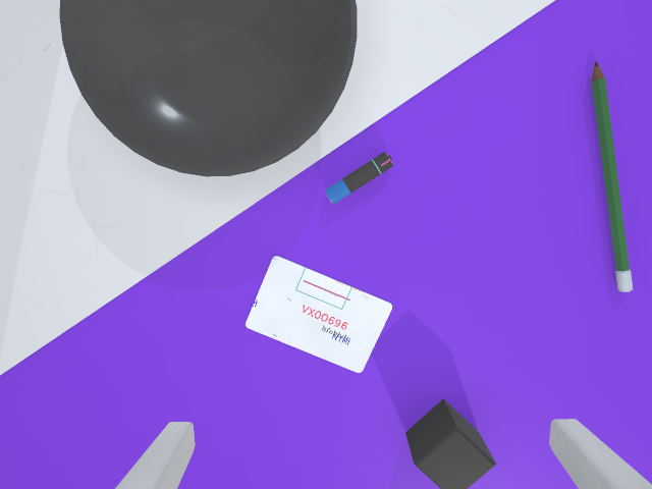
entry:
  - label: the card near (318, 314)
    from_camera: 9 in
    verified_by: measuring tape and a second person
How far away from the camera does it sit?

The answer is 9 in.

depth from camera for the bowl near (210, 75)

It's 8 in away.

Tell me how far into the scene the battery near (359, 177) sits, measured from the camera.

The camera is 8 in from the battery near (359, 177).

